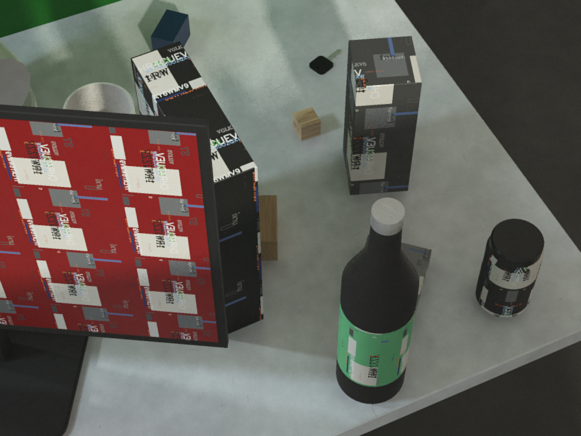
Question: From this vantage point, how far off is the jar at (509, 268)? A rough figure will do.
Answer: 123 centimetres.

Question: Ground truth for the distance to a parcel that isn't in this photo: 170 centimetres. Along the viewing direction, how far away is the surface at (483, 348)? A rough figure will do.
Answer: 129 centimetres.

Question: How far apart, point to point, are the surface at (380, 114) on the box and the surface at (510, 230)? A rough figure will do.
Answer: 20 centimetres.

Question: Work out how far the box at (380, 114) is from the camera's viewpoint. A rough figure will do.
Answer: 130 centimetres.

